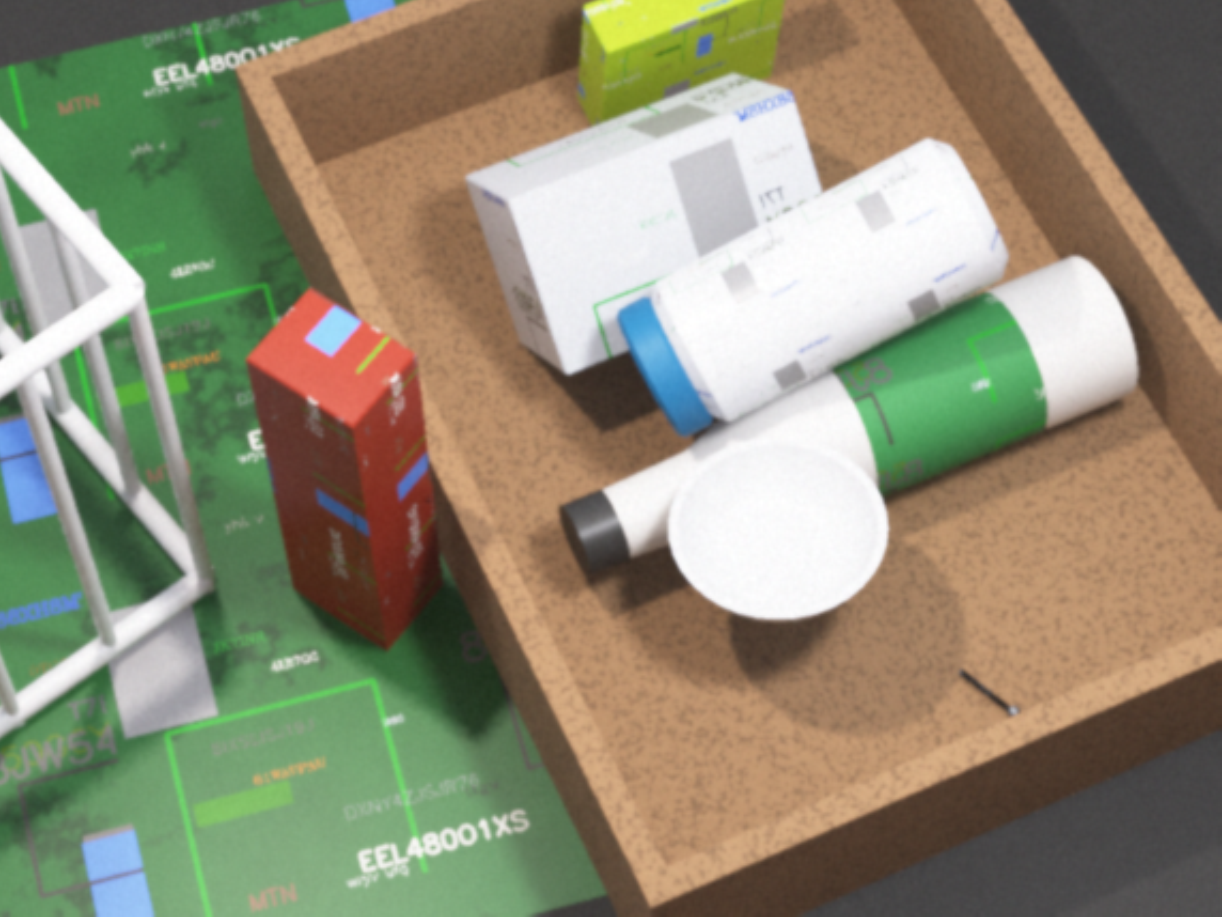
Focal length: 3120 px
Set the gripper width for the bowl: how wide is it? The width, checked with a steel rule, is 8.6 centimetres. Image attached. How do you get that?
Real size = 8.6 cm, as given
So the width is 8.6 cm.
